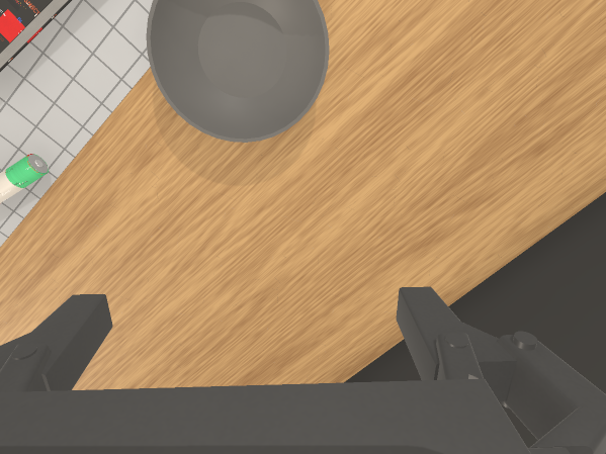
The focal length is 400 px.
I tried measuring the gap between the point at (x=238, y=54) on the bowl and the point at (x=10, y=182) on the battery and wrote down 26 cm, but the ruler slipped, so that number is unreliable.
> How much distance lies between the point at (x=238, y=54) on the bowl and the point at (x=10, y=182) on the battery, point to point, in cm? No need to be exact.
23 cm
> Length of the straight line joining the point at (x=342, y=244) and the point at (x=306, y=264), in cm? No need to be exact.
4 cm
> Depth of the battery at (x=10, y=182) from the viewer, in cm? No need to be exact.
35 cm
